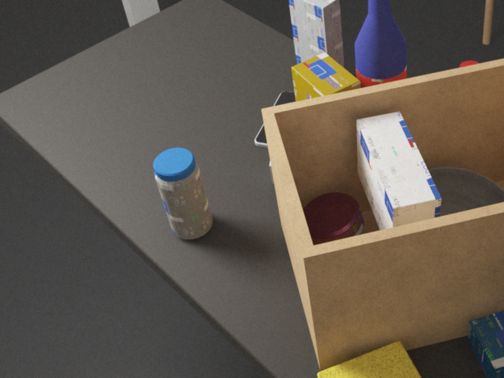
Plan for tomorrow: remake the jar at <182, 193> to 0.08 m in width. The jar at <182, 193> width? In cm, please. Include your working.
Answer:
Depth ~ 108.1 cm
Edges: (162, 200), (203, 187)
Apparent size = sqrt((203 - 162)**2 + (200 - 187)**2) = 43 px
Focal length ~ 770 px
Physical size = depth * apparent size / focal length = 108.1 * 43 / 770 = 6.0 cm
